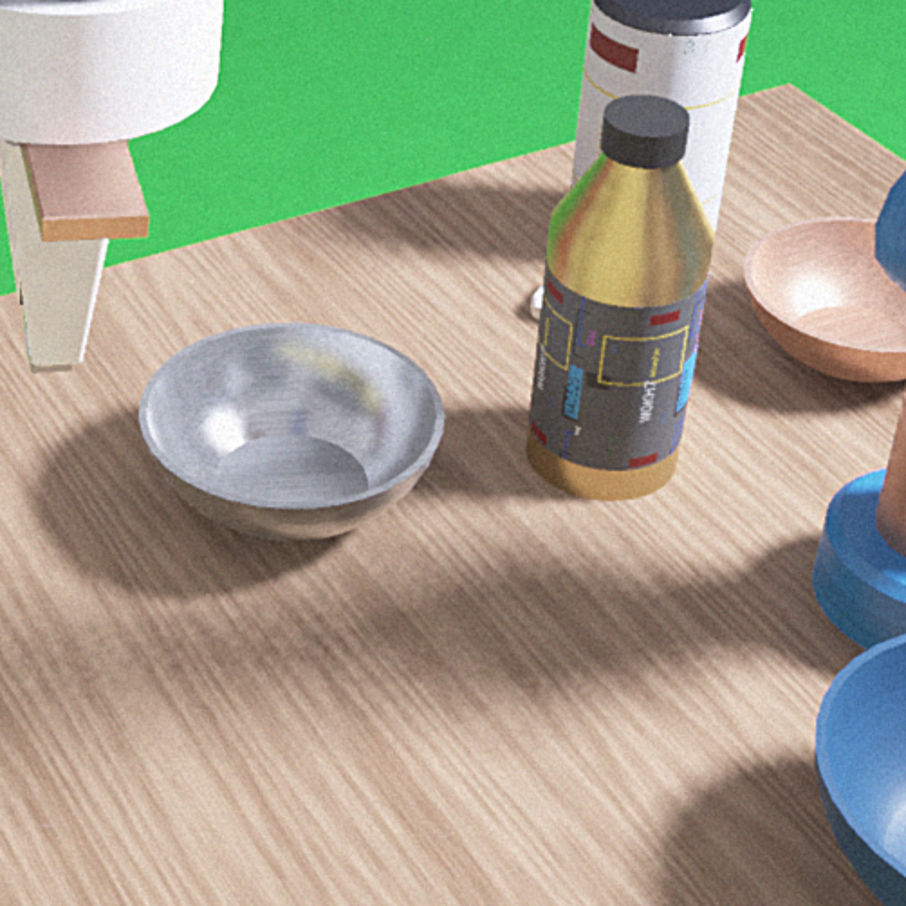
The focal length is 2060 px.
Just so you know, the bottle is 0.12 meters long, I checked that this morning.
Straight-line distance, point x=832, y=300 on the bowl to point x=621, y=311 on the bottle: 0.147 meters.
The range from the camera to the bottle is 0.561 meters.
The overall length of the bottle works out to 0.12 meters.
